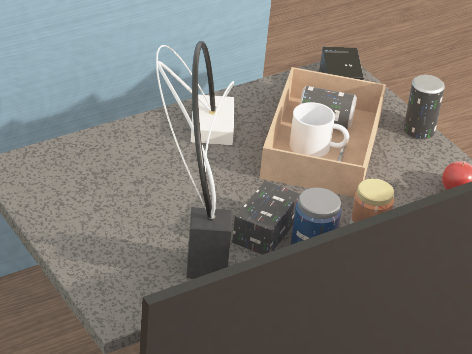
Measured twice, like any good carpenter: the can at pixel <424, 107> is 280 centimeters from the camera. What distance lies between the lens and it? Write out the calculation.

Distance from the camera = 280.0 cm (from the question)
Answer: 280.0 cm
